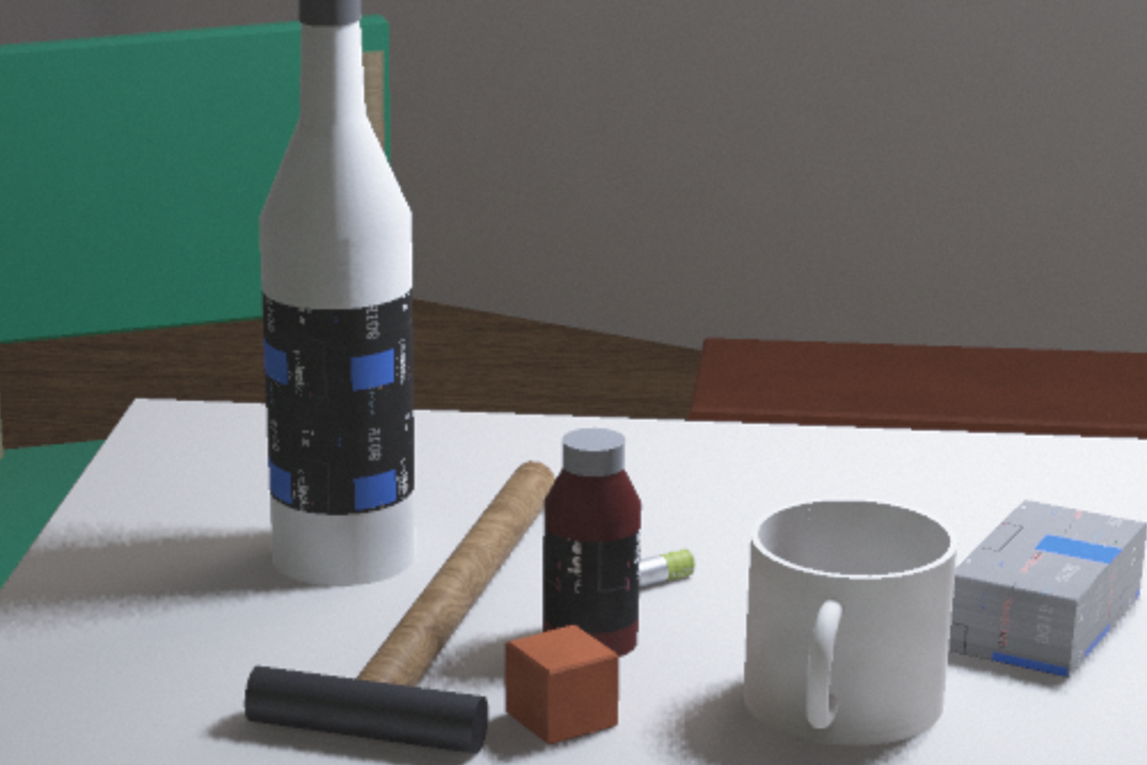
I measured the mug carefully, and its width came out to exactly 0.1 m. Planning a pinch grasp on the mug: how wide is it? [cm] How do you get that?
Physical size ≈ 10.0 cm (as stated)
There's nothing to calculate: the width is 10.0 cm.
